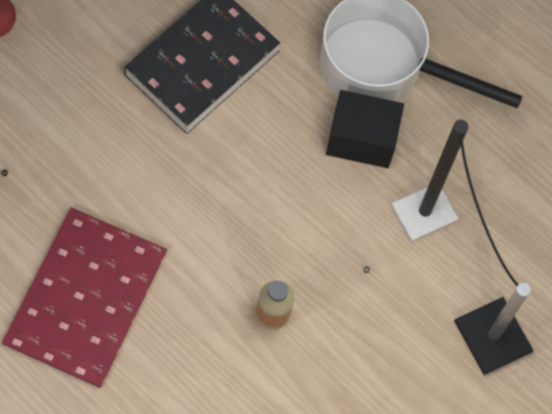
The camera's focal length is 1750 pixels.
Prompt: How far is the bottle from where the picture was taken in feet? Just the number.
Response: 8.8

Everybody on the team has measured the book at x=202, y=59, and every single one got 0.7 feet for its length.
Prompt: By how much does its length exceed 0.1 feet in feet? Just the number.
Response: 0.6

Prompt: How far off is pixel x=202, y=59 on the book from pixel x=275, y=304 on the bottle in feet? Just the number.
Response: 1.4

